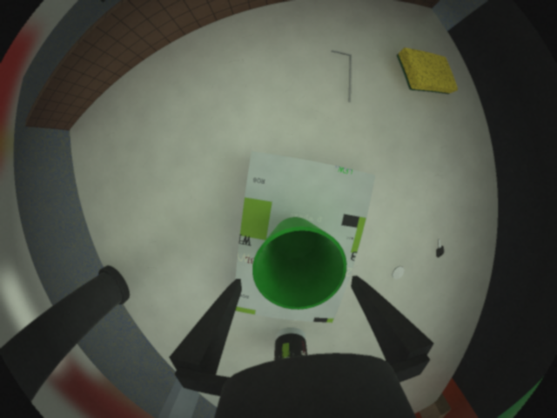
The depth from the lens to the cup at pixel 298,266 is 222 mm.
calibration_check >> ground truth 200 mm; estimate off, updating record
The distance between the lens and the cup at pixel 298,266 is 200 mm.
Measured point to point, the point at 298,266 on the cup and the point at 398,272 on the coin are 169 mm apart.
